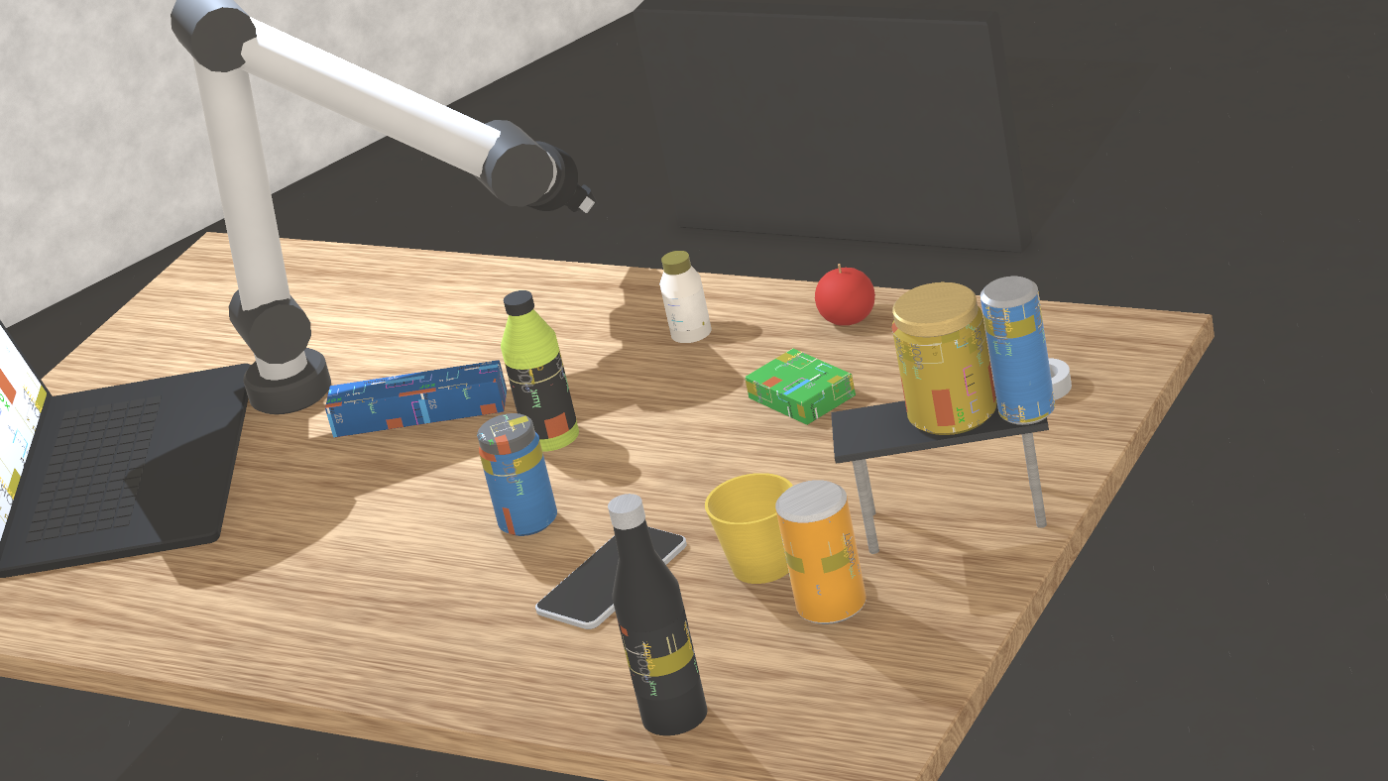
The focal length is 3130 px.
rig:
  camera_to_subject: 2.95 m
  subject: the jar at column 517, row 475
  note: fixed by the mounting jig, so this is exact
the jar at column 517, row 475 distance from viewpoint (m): 2.95
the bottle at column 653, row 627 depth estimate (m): 2.62
